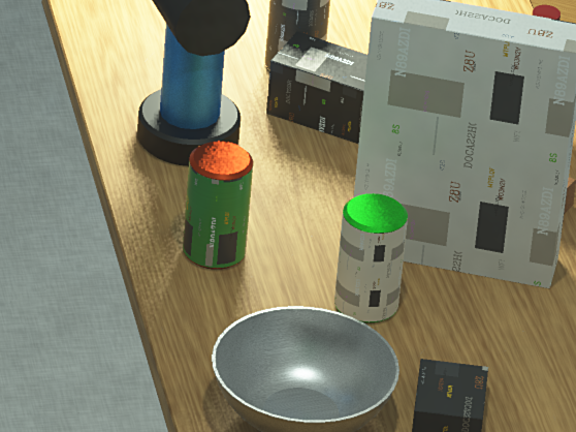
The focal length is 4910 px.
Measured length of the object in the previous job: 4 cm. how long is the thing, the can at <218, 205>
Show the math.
Depth ≈ 507.9 cm
Edge pixels: (213, 269), (222, 142)
Apparent size = √((222 − 213)² + (269 − 142)²) = 127 px
True size = depth × apparent size / focal length = 507.9 × 127 / 4910 = 13.1 cm
